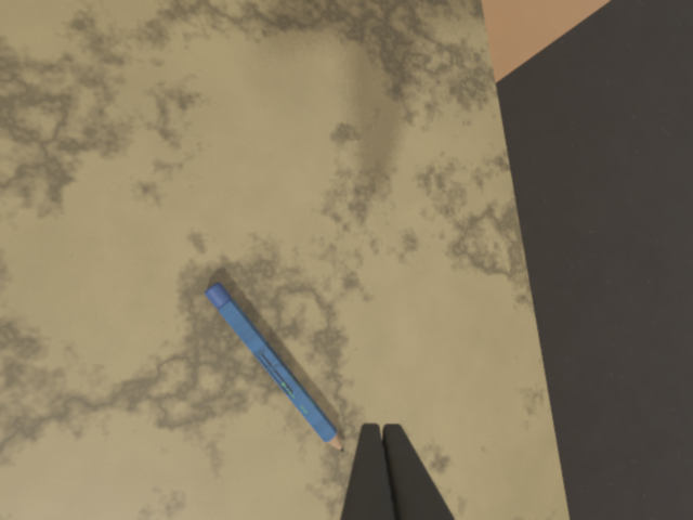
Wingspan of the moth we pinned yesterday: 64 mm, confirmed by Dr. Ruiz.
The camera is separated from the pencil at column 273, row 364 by 190 mm.
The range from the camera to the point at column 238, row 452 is 188 mm.
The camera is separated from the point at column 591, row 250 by 591 mm.
